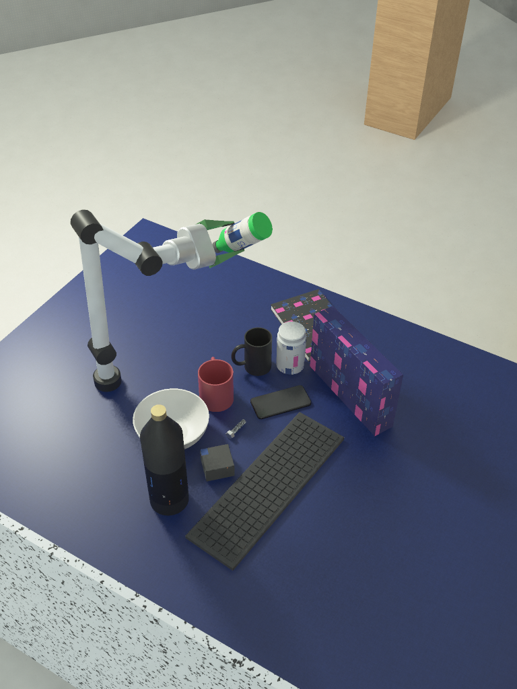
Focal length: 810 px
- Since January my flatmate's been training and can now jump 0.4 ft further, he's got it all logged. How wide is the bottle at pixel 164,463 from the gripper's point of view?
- 0.3 ft
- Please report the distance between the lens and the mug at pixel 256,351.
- 6.7 ft
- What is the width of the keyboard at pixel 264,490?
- 0.4 ft
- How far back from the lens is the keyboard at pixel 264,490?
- 6 ft
